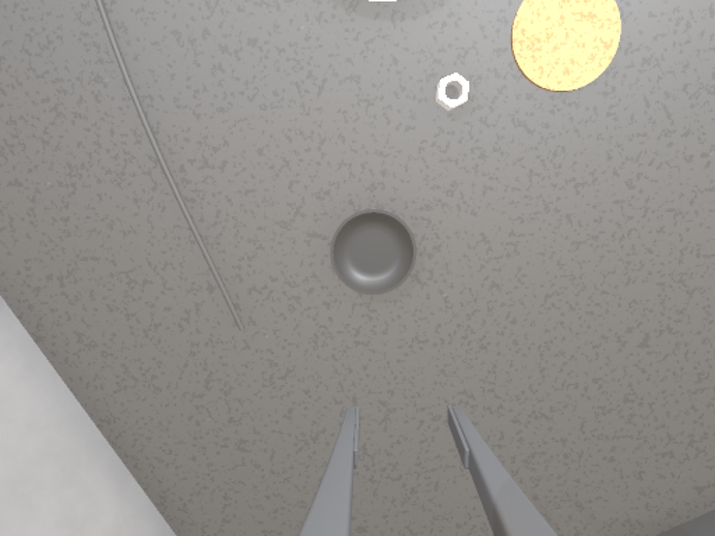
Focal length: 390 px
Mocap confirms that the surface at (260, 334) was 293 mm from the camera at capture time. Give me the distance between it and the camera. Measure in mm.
293

